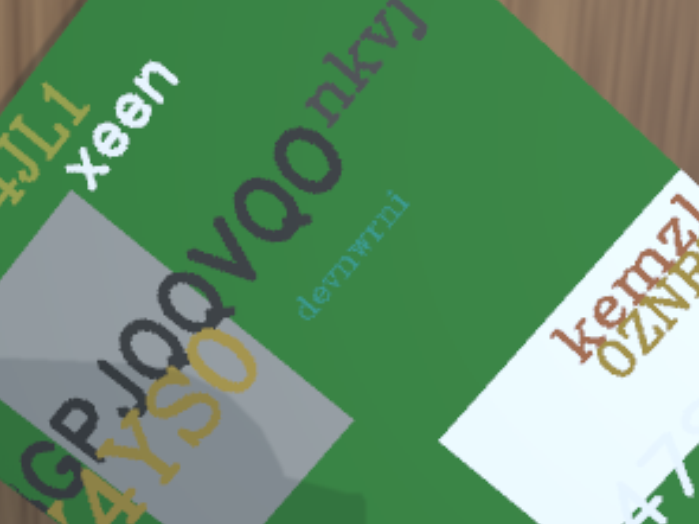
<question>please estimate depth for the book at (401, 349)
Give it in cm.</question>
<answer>approximately 20 cm</answer>
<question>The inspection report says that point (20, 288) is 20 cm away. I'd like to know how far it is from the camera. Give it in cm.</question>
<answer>20 cm</answer>
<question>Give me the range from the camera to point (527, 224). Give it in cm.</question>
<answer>approximately 19.3 cm</answer>
